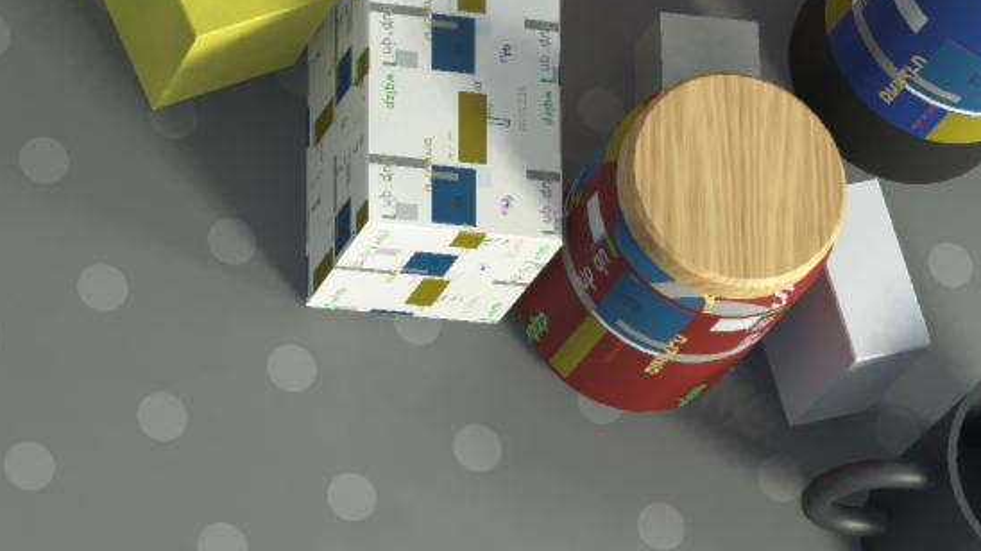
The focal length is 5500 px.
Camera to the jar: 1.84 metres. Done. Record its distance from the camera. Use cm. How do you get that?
Depth = 184.0 cm (given)
No estimate is needed, so the answer is 184.0 cm.
